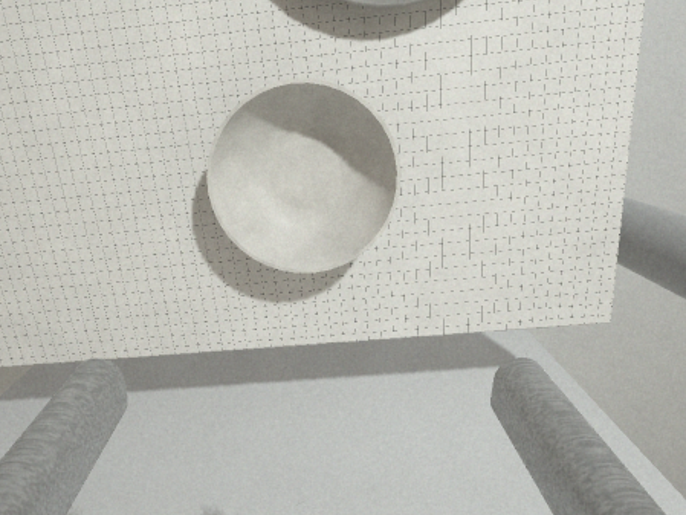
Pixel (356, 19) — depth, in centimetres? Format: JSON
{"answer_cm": 37.5}
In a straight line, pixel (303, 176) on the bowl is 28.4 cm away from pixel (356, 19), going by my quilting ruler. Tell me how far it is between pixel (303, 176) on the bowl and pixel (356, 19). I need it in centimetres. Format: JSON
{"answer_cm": 28.4}
